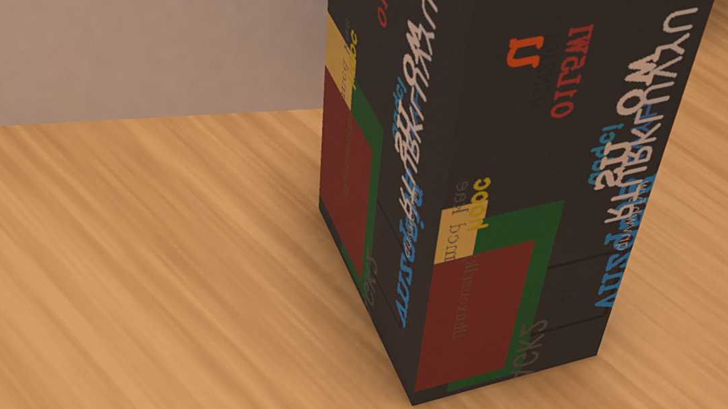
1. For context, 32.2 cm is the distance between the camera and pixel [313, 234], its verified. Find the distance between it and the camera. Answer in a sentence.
The camera sees pixel [313, 234] at a depth of 32.2 cm.
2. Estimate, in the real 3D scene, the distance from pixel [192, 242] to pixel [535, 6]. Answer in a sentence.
The 3D distance between pixel [192, 242] and pixel [535, 6] comes to 14.6 cm.
